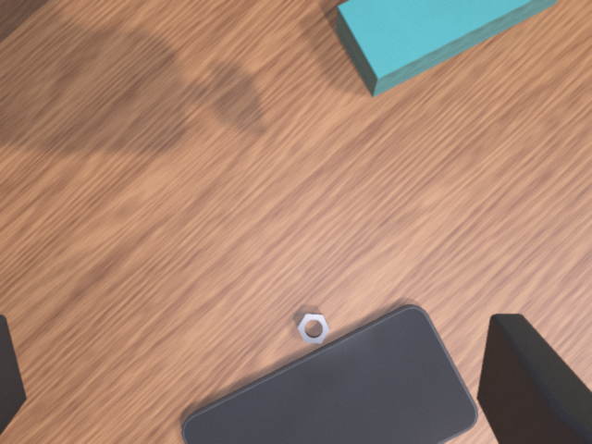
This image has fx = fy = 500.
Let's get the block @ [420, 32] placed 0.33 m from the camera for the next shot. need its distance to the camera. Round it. 0.28 m.
